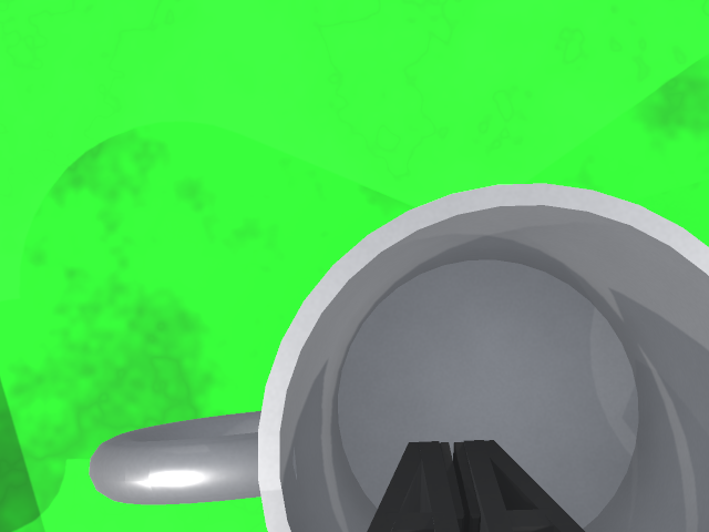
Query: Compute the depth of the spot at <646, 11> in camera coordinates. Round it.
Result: about 8 inches
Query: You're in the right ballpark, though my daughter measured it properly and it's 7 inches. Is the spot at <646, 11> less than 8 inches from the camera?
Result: yes
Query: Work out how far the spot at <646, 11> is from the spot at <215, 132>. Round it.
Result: about 4 inches
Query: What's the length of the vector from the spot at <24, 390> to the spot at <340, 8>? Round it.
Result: about 4 inches
